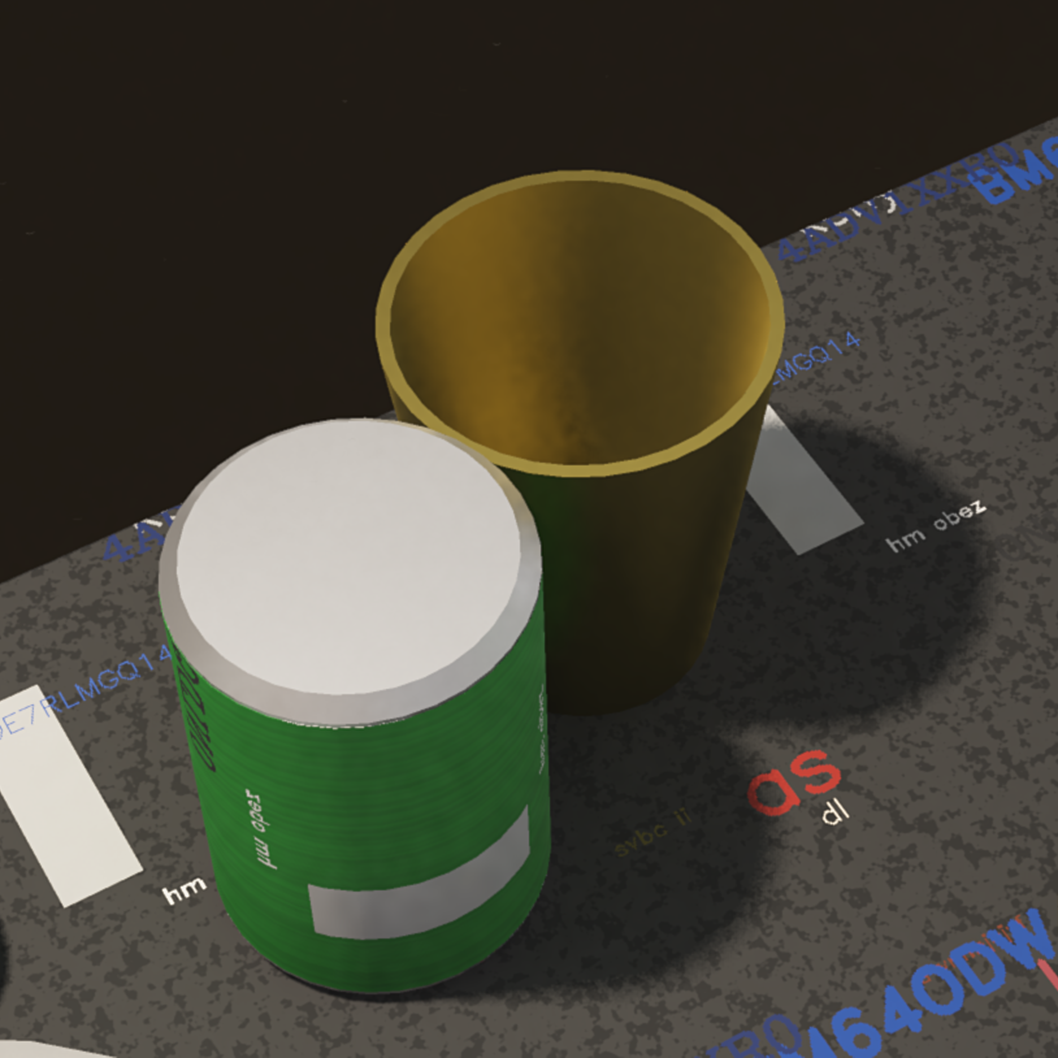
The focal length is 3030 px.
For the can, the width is 7.1cm.
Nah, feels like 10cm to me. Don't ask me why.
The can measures 7.1cm across.
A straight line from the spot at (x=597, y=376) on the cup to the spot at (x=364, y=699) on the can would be 15.2cm long.
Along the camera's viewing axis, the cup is 69.2cm out.
